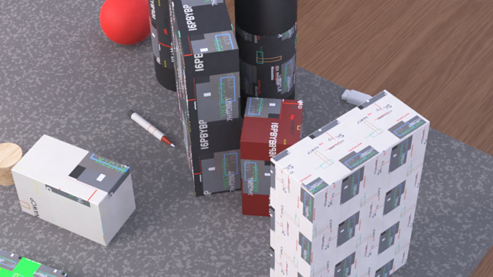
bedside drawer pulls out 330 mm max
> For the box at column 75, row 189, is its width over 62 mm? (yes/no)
yes
